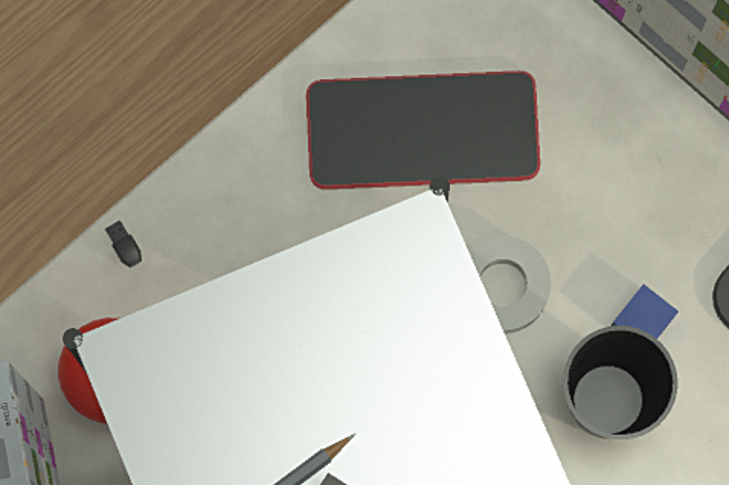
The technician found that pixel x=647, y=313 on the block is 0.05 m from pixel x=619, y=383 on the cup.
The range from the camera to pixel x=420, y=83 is 1.94 m.
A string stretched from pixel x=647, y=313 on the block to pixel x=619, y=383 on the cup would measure 0.05 m.
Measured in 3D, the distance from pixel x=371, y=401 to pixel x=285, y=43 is 1.41 m.
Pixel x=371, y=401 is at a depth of 1.38 m.
